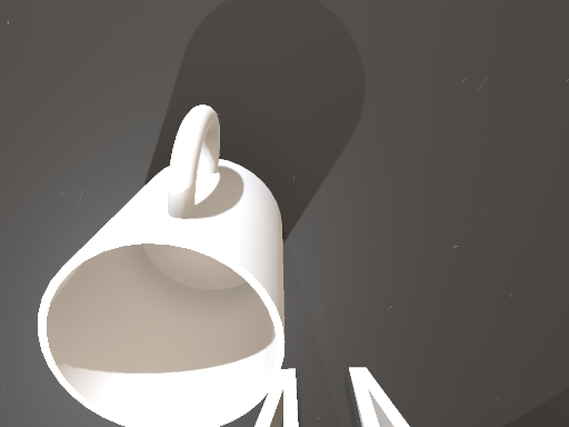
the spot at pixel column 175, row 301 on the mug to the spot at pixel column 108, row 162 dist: 9.1 centimeters
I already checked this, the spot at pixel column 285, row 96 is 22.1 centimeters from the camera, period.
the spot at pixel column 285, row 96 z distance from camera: 22.1 centimeters
